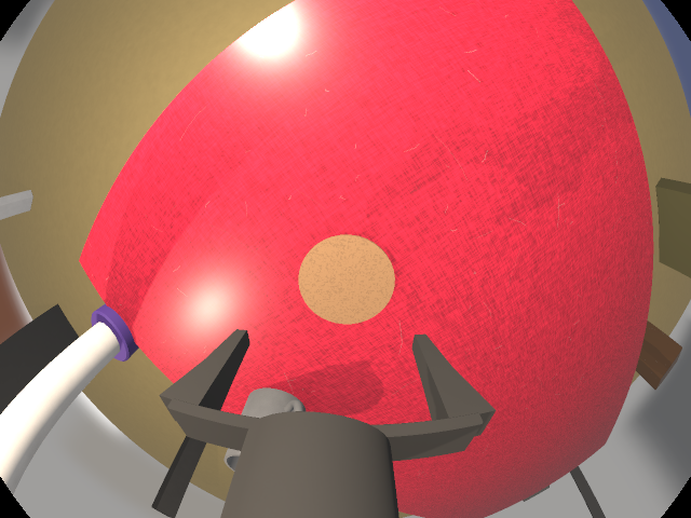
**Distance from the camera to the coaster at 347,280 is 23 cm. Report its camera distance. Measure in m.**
0.23

